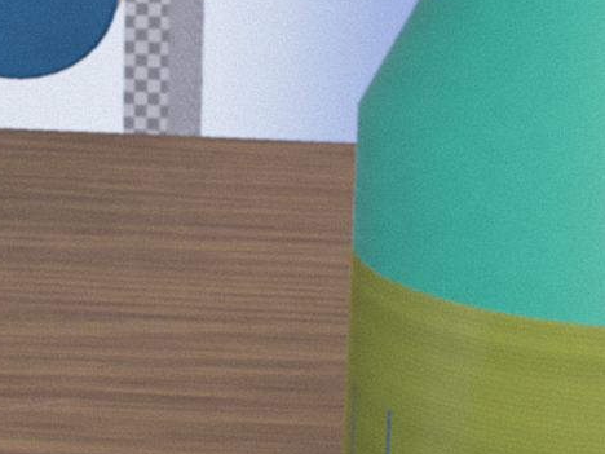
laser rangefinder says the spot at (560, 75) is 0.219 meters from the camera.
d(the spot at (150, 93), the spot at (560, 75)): 1.453 meters
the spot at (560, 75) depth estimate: 0.219 meters
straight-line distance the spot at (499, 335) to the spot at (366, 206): 0.024 meters
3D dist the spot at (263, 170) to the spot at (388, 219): 0.489 meters
